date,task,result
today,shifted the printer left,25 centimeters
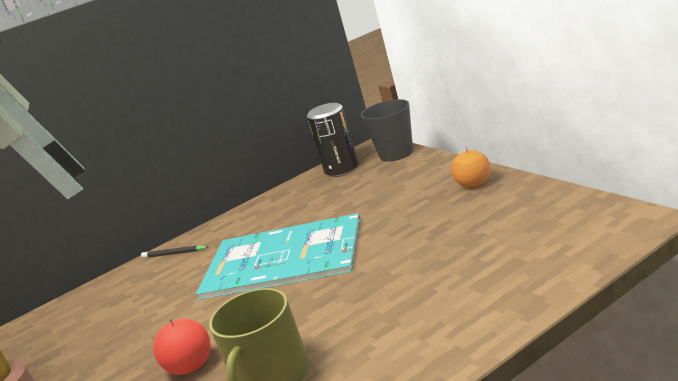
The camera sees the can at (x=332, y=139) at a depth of 127.2 centimeters.
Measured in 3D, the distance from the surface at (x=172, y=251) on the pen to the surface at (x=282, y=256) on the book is 23.3 centimeters.
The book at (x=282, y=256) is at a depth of 106.3 centimeters.
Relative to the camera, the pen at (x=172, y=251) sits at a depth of 119.4 centimeters.
